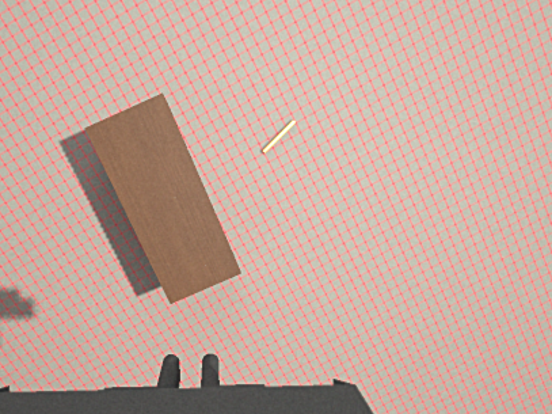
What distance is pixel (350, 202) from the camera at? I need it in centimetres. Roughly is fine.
39 centimeters
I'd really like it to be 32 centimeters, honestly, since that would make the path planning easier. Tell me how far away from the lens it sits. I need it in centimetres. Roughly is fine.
39 centimeters
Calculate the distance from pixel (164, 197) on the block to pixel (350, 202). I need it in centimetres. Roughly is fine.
16 centimeters
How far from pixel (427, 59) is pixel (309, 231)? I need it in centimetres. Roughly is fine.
16 centimeters
